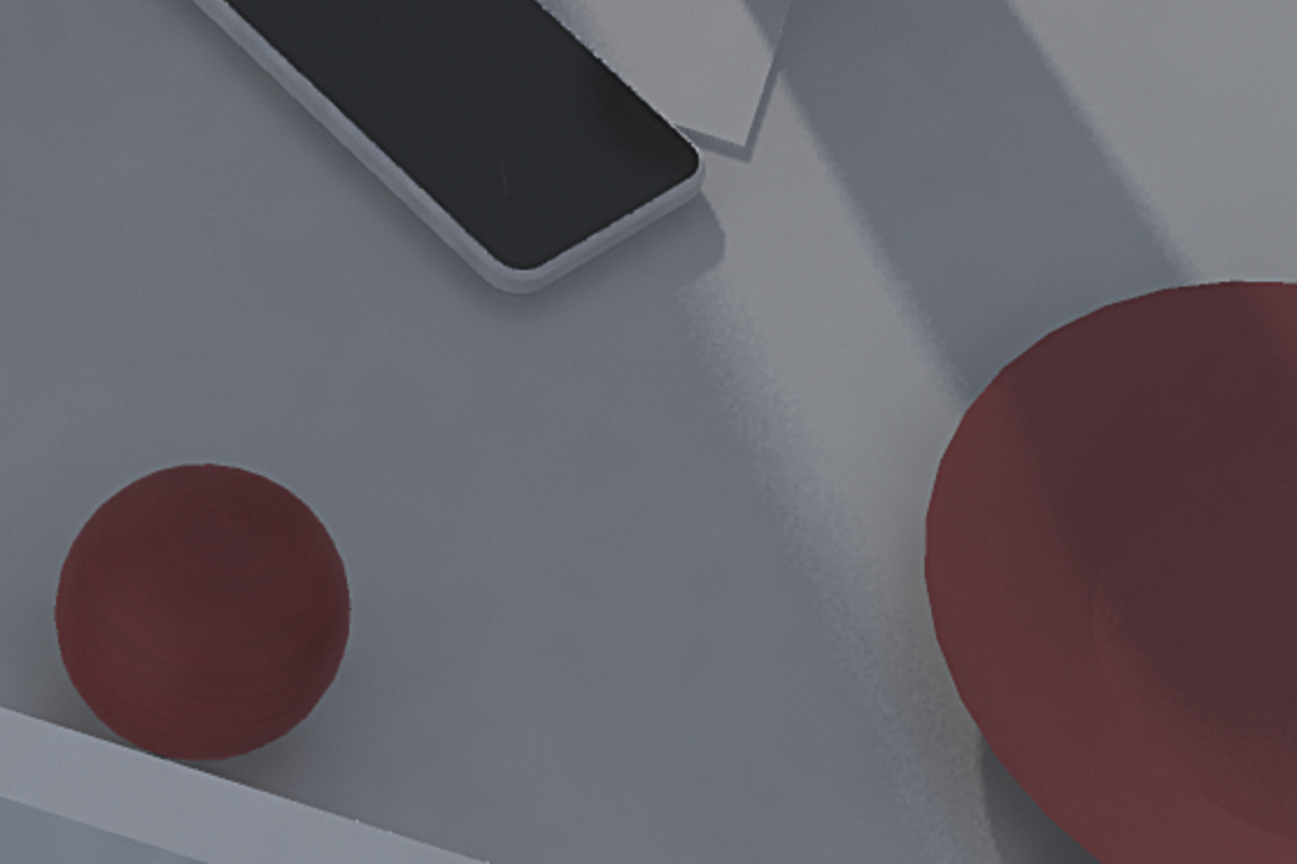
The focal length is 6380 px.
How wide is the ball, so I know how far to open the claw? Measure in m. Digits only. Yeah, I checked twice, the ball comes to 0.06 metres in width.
0.06

